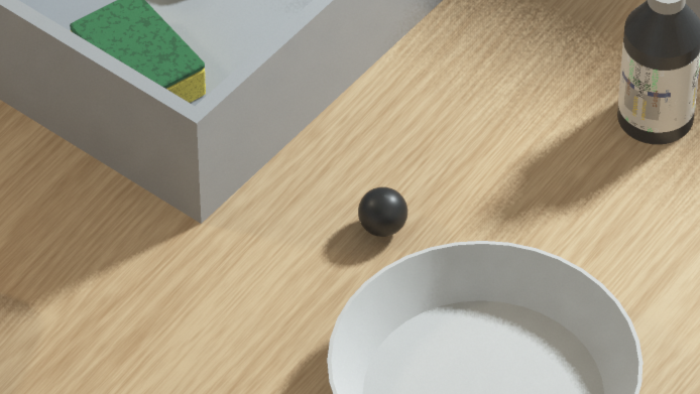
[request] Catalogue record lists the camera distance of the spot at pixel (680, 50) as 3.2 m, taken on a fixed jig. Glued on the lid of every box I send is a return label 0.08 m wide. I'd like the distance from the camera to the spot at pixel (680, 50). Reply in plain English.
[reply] The depth is 3.2 m.
